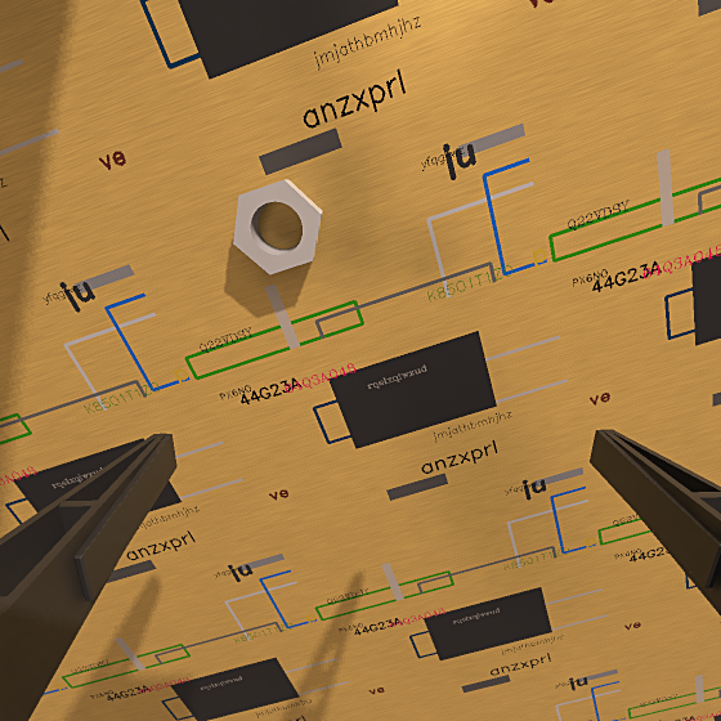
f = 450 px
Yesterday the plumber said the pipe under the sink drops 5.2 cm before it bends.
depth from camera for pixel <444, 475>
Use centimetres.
Measured from the camera, pixel <444, 475> is 24.6 cm away.
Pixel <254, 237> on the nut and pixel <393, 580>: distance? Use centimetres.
The segment joining pixel <254, 237> on the nut and pixel <393, 580> has a length of 21.3 cm.
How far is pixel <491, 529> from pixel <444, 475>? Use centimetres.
The Euclidean distance from pixel <491, 529> to pixel <444, 475> measures 4.9 cm.
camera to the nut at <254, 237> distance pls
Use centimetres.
The nut at <254, 237> is at a depth of 18.2 cm.
